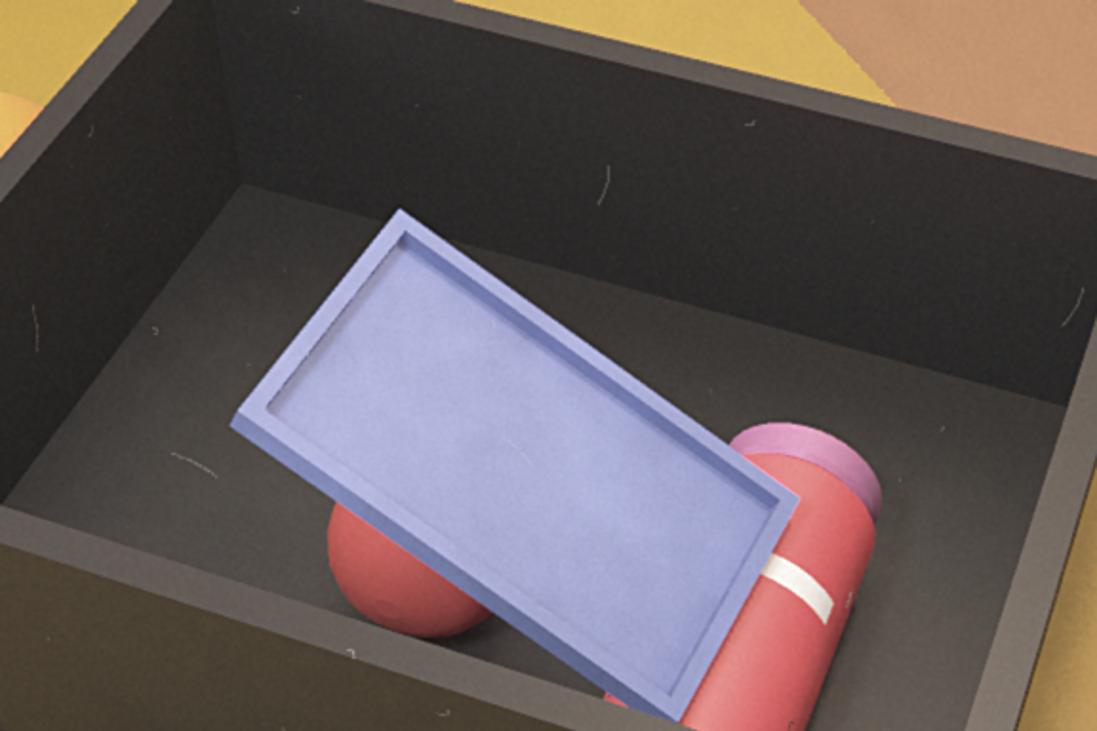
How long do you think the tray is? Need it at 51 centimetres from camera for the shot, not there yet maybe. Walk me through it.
Distance from the camera ~ 66.3 cm
Edges: (312, 316), (734, 617)
Apparent size = sqrt((734 - 312)**2 + (617 - 316)**2) = 518 px
Focal length ~ 2080 px
True size = distance from the camera * apparent size / focal length = 66.3 * 518 / 2080 = 16.5 cm
